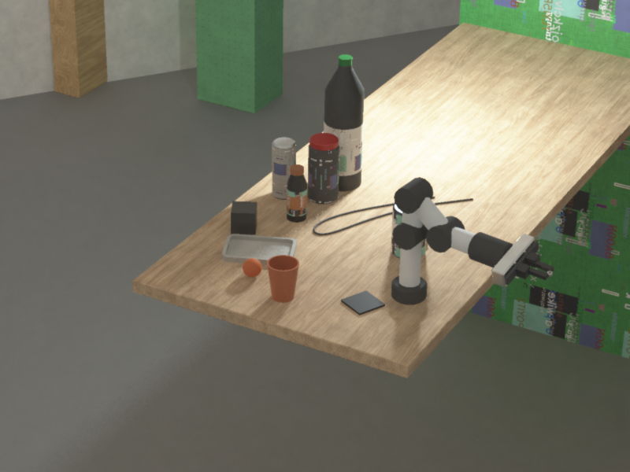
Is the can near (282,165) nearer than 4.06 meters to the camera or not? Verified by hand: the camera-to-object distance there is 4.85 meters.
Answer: no
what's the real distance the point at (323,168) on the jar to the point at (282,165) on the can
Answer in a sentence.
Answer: A straight line from the point at (323,168) on the jar to the point at (282,165) on the can would be 0.12 meters long.
